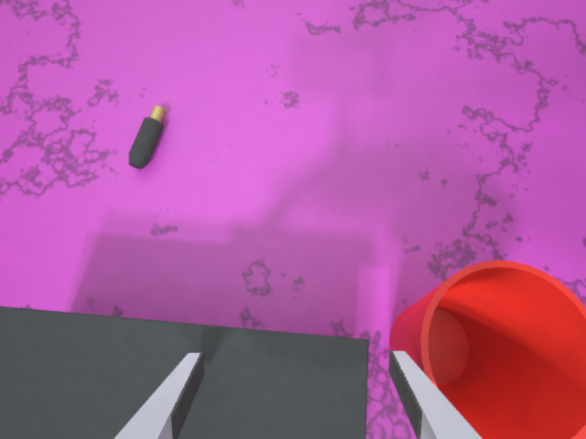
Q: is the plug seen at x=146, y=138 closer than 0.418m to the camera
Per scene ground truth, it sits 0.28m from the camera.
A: Yep
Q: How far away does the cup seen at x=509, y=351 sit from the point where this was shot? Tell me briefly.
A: The camera is 0.208m from the cup seen at x=509, y=351.
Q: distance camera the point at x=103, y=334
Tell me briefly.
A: It's 0.176m away.
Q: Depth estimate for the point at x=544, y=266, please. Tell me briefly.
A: The camera is 0.267m from the point at x=544, y=266.
